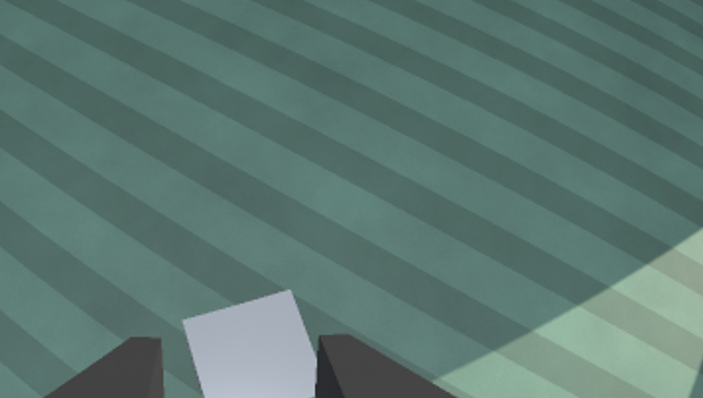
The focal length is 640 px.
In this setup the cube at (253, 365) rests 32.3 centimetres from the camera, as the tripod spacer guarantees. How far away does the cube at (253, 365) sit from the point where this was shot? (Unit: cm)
32.3 centimetres
